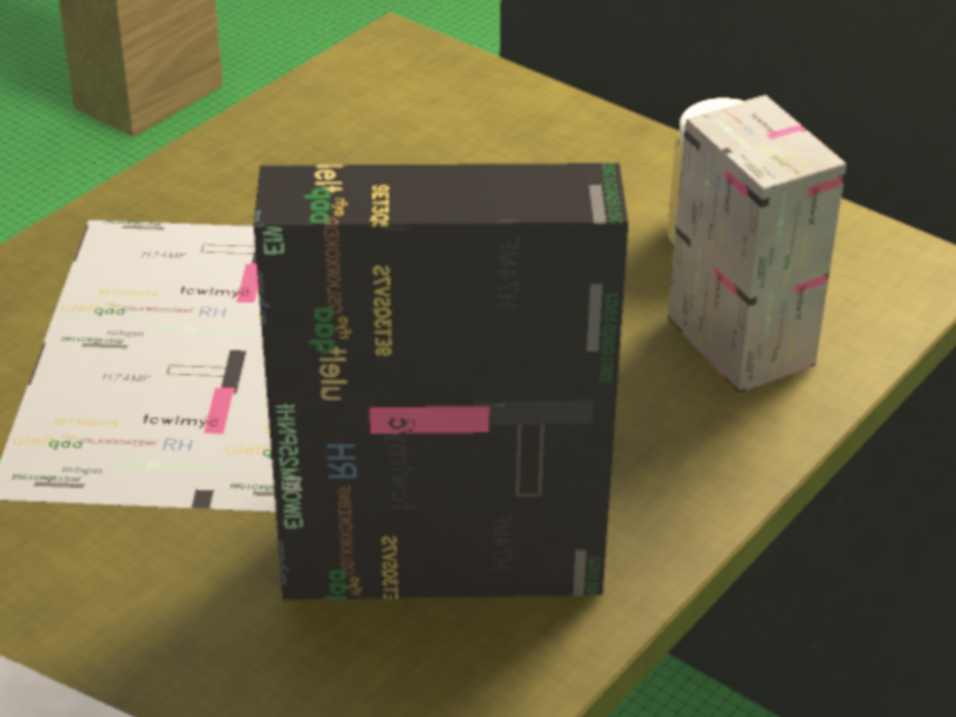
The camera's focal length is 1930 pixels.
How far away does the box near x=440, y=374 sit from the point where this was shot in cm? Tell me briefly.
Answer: I'd say 102.8 cm.
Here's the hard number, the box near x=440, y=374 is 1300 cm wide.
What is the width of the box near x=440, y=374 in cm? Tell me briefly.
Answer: 1300 cm can't be right. It looks like about 18.7 cm.
